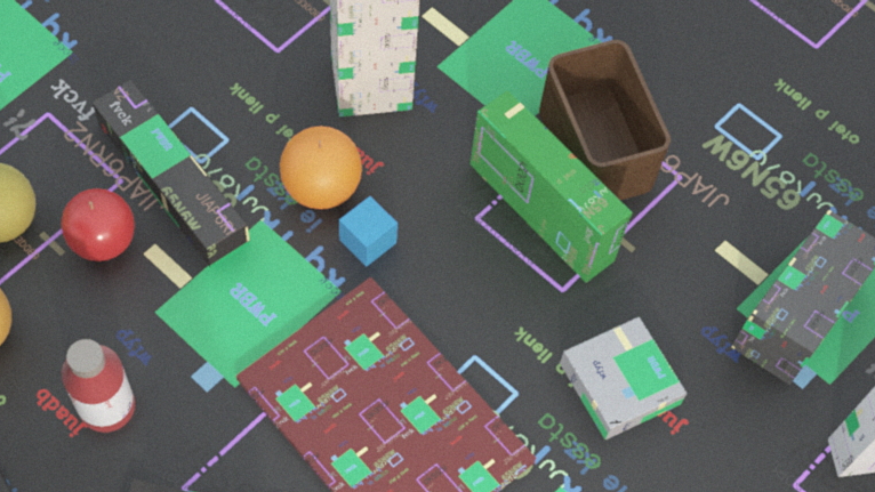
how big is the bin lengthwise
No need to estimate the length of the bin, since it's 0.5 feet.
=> 0.5 feet.
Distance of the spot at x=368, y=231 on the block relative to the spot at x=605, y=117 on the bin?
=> Approximately 0.9 feet.
